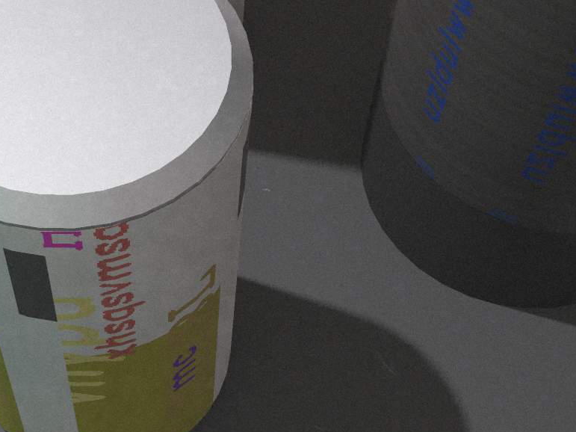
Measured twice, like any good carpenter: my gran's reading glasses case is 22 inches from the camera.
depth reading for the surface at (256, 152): 14 inches
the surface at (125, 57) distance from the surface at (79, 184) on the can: 1 inch
